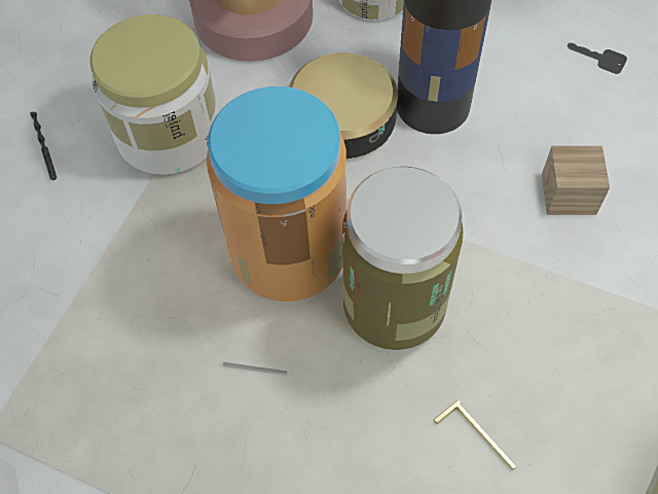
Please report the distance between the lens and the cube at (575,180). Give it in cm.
59.1 cm
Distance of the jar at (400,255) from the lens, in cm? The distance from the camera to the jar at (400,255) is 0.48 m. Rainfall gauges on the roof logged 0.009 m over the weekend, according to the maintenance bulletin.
48 cm
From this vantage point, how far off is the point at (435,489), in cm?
54.2 cm
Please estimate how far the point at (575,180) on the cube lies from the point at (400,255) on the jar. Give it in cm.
20.1 cm
